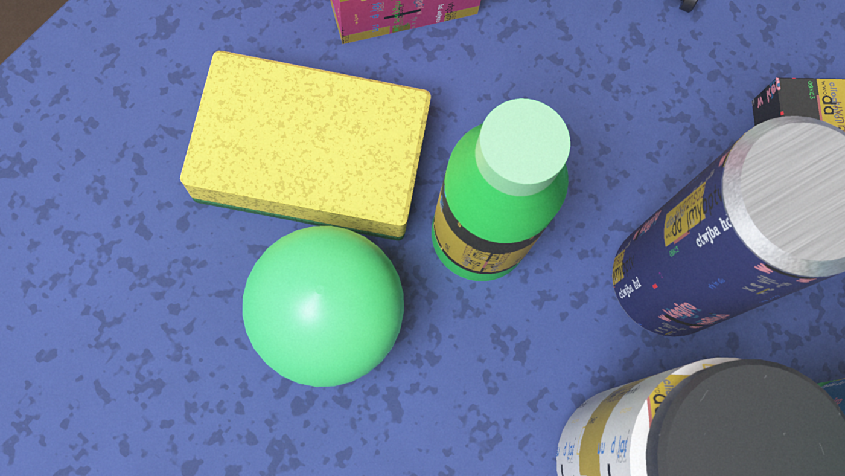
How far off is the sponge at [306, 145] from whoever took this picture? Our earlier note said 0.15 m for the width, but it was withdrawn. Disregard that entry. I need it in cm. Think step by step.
True span ≈ 6.7 cm
Endpoints: (289, 220), (318, 69)
Span in pixels = √((318 − 289)² + (220 − 69)²) = 154 px
Focal length ≈ 860 px
Distance from the camera = focal length × true span ÷ span in pixels = 860 × 6.7 ÷ 154 = 37.4 cm
